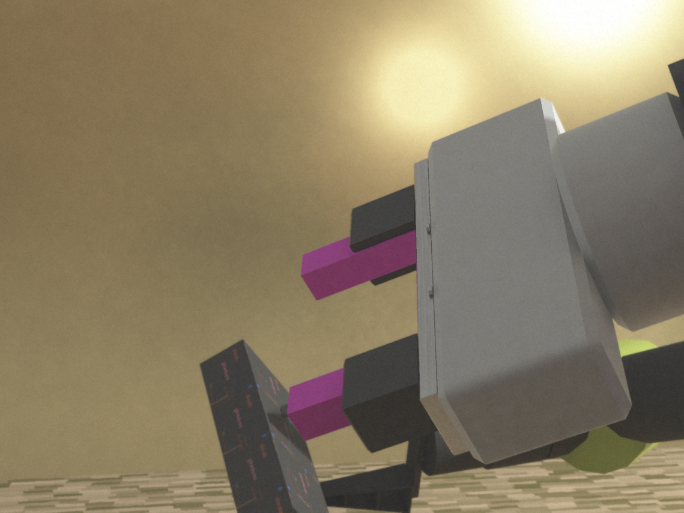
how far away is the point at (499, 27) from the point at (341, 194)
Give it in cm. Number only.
66.4
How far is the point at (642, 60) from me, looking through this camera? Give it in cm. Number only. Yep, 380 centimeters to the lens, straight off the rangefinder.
380
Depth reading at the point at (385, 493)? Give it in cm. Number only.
109.2
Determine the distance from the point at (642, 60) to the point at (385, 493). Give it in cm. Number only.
294.1
